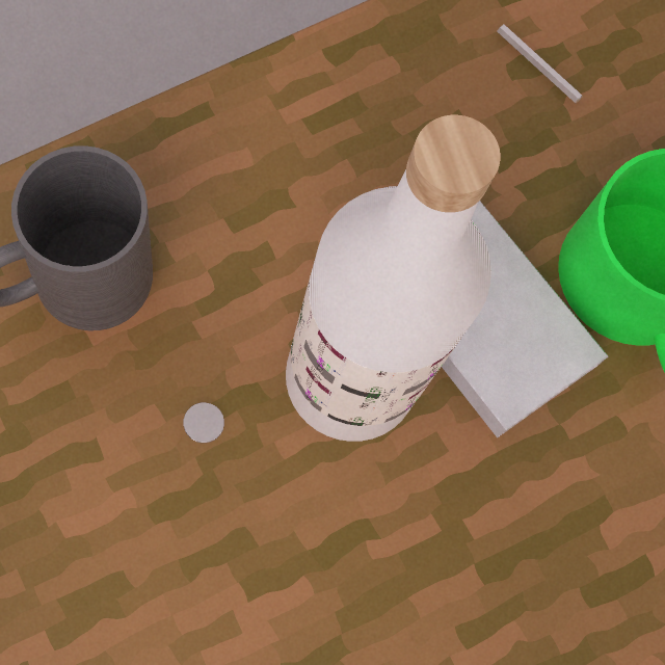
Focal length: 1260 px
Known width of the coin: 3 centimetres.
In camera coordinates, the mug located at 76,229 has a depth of 97 centimetres.
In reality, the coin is 3 centimetres wide.
